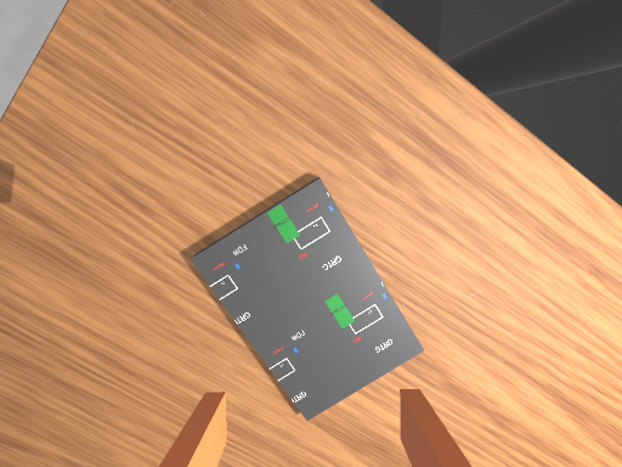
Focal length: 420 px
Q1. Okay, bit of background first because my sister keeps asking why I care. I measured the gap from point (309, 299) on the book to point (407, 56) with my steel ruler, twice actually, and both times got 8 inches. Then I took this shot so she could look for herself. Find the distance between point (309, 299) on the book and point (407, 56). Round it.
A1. 8 inches

